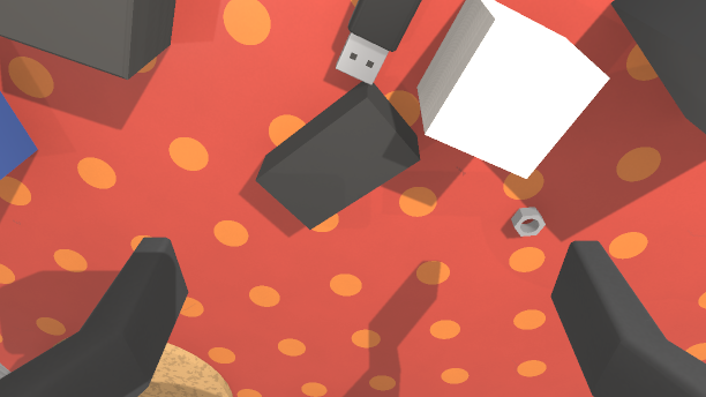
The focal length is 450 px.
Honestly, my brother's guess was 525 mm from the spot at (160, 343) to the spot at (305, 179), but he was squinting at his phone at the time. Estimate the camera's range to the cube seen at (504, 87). approximately 107 mm
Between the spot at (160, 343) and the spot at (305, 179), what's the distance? approximately 62 mm
